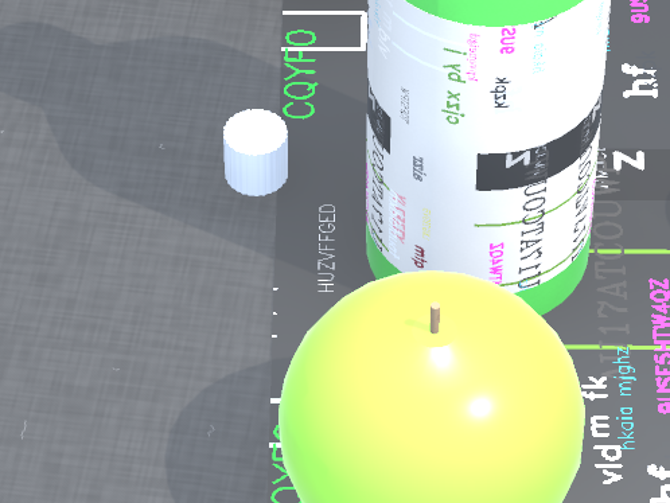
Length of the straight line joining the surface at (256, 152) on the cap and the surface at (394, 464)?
165 mm

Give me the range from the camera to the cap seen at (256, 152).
999 mm

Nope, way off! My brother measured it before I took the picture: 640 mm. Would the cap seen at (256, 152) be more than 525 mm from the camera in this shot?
yep

